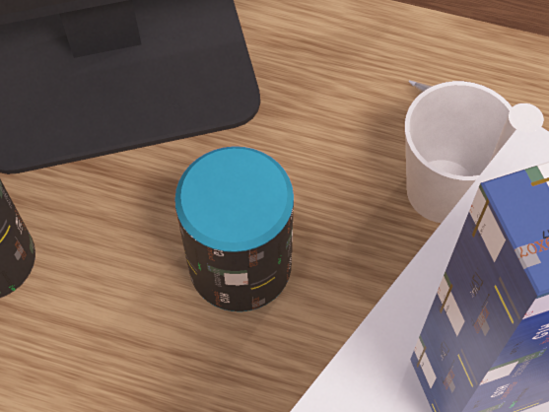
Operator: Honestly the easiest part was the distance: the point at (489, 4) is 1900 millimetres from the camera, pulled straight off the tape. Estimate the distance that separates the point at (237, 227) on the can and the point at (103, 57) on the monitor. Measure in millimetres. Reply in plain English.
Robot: The Euclidean distance from the point at (237, 227) on the can to the point at (103, 57) on the monitor measures 270mm.
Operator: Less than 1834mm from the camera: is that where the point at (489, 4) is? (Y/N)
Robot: N
